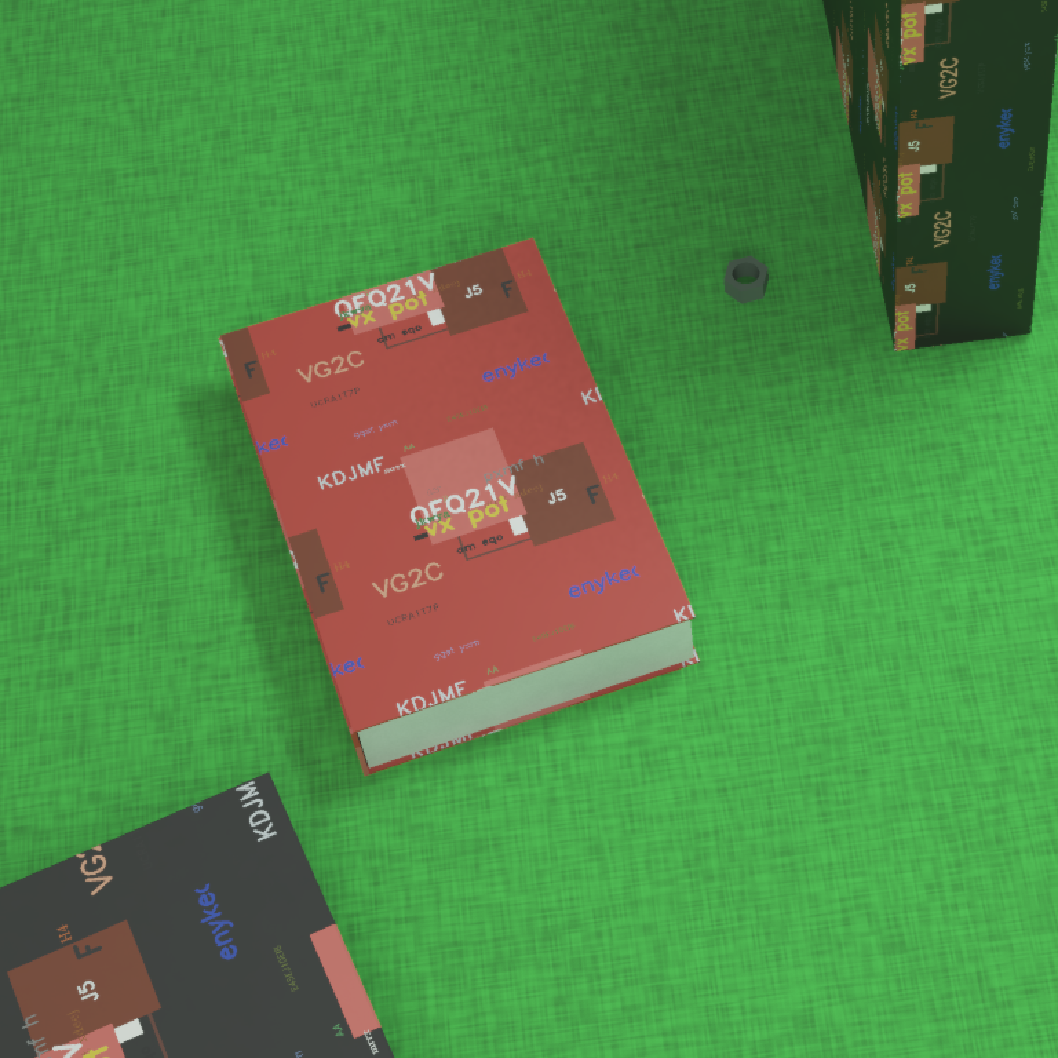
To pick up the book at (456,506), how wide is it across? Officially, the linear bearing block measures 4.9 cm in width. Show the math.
Distance ≈ 98.4 cm
Opposite edges: (291, 556), (621, 445)
Apparent size = √((621 - 291)² + (556 - 445)²) = 348 px
Focal length ≈ 2670 px
Physical size = distance × apparent size / focal length = 98.4 × 348 / 2670 = 12.8 cm
